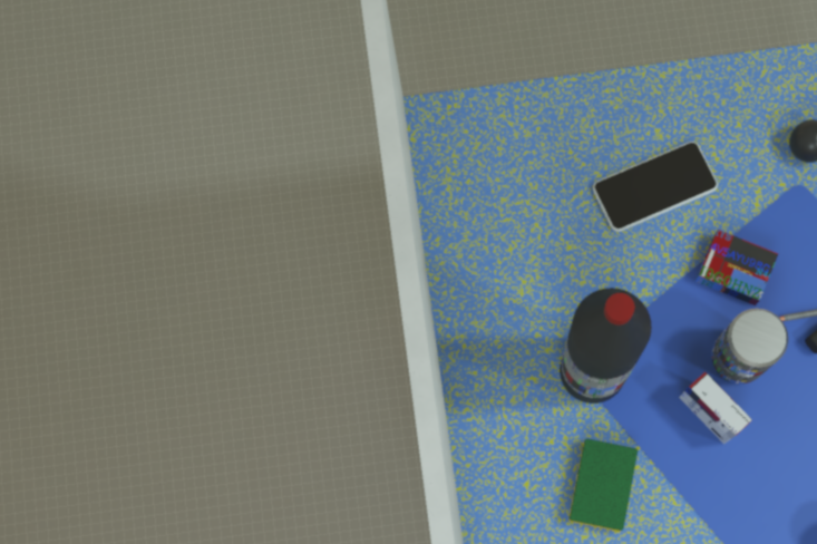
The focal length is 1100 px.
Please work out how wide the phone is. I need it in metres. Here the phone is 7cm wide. 0.07 m, as you mentioned.
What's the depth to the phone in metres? 1.41 m.
